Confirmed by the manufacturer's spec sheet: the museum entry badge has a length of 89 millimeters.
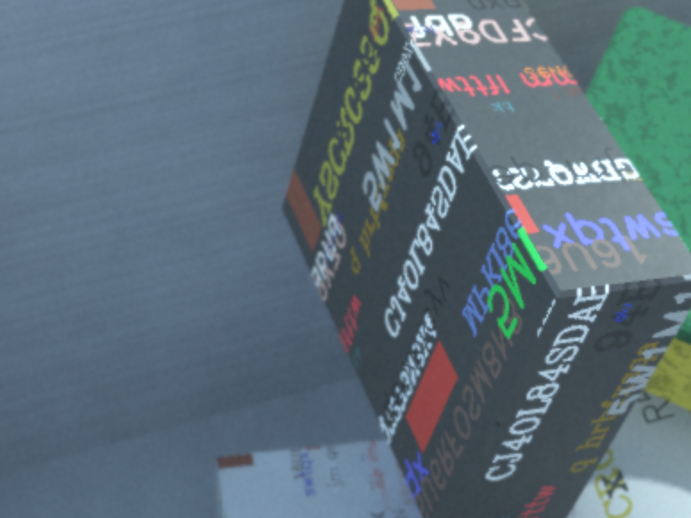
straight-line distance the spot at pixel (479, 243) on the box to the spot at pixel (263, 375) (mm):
218
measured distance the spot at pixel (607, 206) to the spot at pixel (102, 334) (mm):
199
